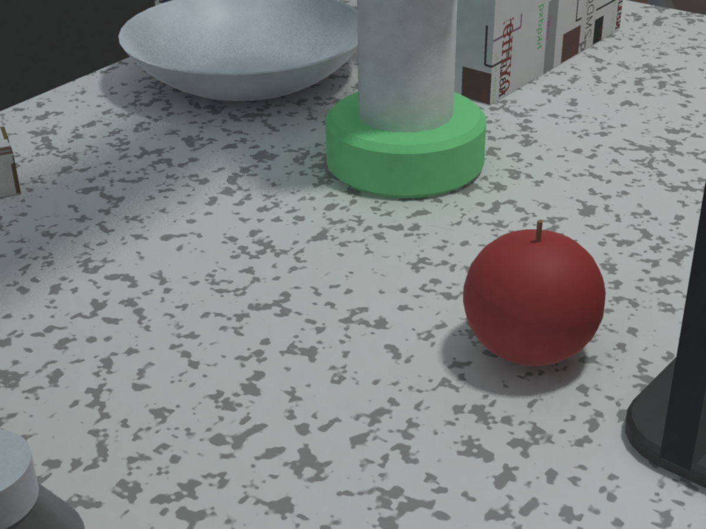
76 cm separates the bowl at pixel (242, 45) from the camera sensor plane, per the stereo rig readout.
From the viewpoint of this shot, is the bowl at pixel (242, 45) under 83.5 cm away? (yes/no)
yes

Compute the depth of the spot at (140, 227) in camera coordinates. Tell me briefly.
56 cm.

